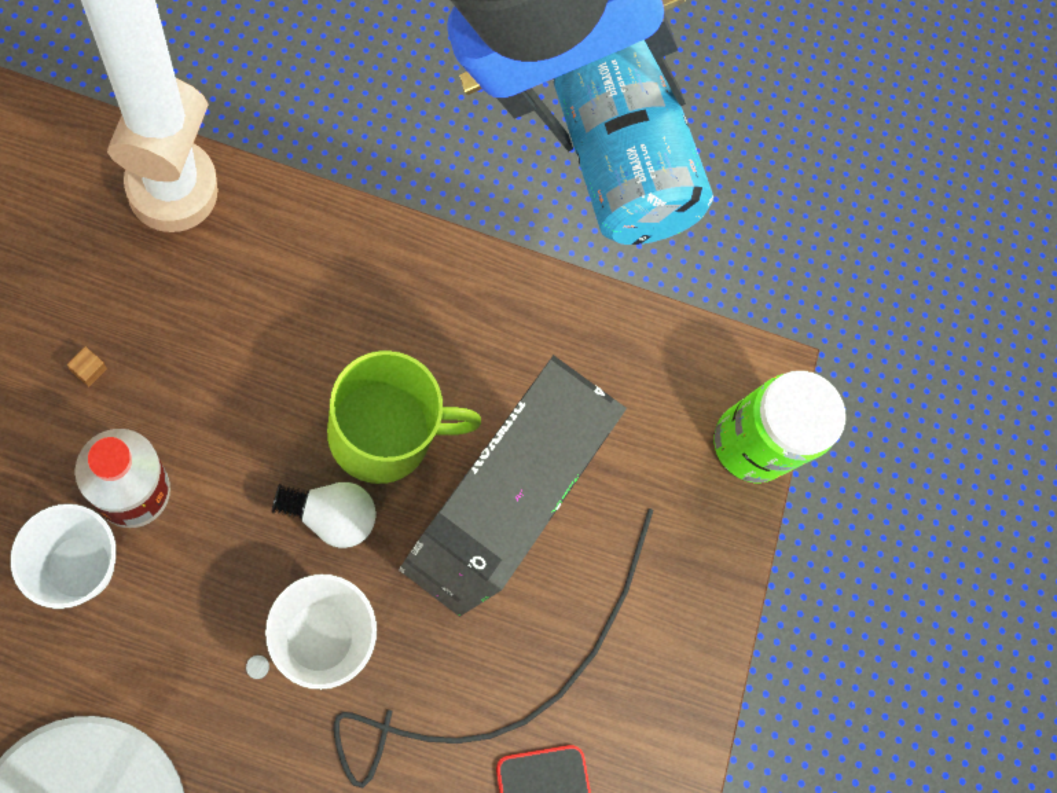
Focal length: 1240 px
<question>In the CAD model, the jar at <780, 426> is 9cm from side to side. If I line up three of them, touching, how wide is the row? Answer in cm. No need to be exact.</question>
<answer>27cm.</answer>
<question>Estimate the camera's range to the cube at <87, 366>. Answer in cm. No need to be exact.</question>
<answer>138cm.</answer>
